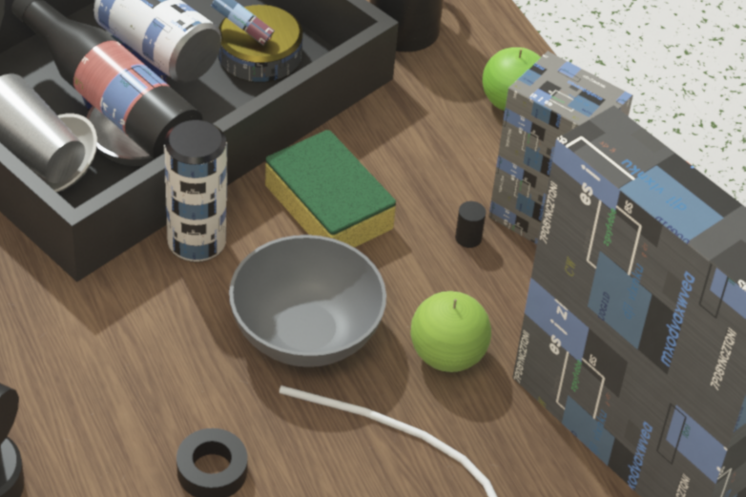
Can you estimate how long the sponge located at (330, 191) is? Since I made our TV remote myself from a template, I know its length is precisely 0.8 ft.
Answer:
Probably 0.4 ft.
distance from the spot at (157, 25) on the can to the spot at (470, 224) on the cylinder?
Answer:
The distance is about 1.2 ft.
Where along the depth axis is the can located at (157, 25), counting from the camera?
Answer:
About 5.6 ft from the camera.
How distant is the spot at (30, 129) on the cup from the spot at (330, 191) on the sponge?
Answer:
Roughly 0.9 ft in a straight line.
